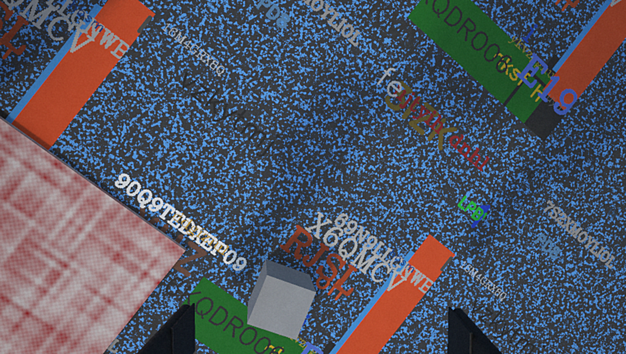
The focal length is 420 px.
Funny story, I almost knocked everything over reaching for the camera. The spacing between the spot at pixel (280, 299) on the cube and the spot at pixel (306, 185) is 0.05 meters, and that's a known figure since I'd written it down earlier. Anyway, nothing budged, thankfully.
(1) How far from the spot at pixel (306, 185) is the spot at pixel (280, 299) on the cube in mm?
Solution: 50 mm
